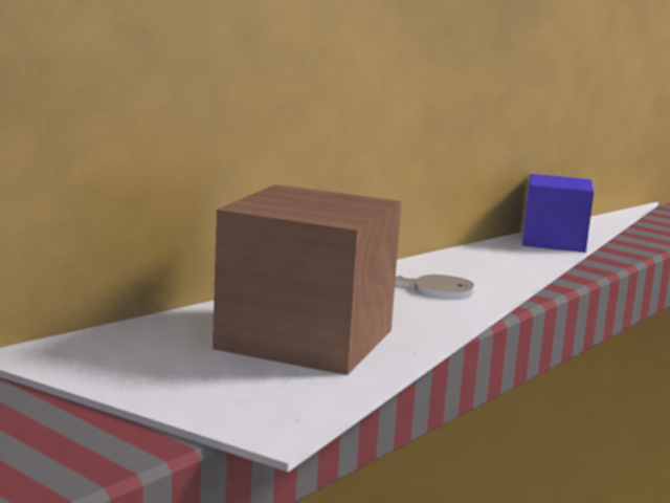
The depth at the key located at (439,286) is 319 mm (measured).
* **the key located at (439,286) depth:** 319 mm
